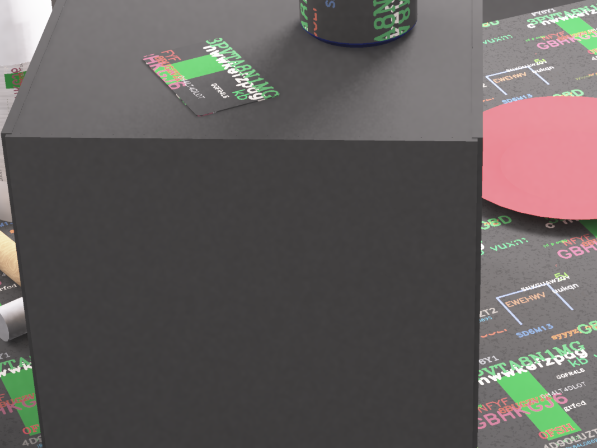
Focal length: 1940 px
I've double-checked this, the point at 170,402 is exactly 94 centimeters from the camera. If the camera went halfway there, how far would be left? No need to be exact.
It works out to 47 centimeters.
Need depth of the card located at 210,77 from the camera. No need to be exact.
Depth: 91 centimeters.
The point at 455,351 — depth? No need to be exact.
The depth is 91 centimeters.
